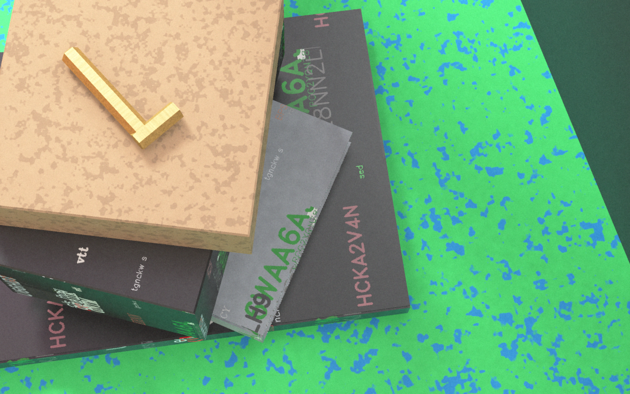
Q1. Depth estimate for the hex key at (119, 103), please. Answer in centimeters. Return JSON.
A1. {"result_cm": 51.2}

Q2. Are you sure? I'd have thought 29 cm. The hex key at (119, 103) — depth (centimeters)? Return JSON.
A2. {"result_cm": 51.2}

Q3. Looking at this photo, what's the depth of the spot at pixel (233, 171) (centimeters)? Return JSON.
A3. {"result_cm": 51.2}

